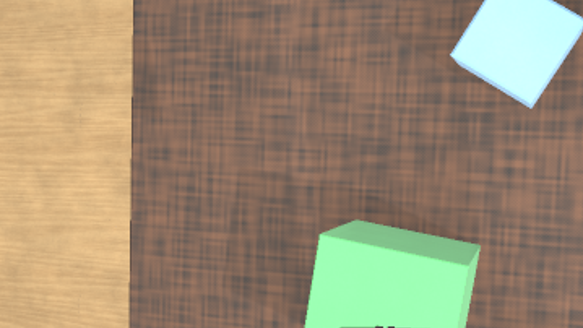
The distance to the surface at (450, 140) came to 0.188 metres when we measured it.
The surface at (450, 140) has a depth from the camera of 0.188 metres.
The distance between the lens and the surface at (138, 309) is 0.223 metres.
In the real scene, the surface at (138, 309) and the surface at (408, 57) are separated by 0.115 metres, point to point.
